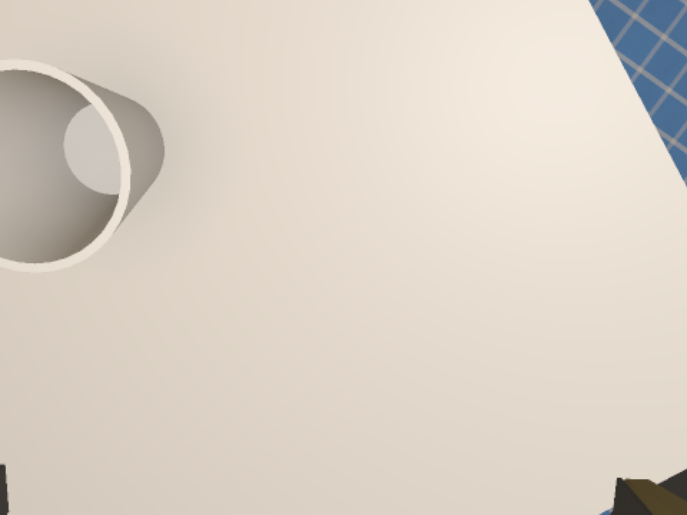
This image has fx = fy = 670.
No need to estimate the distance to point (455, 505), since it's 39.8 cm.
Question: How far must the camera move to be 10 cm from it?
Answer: 29.8 cm

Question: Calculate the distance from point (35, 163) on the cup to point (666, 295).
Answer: About 33.2 cm

